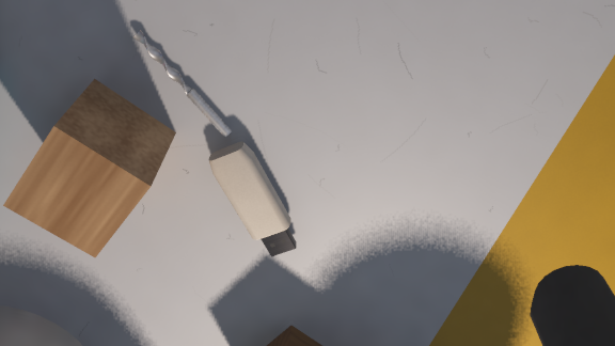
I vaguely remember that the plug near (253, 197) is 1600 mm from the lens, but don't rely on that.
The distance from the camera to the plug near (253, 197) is 252 mm.
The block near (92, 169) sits 211 mm from the camera.
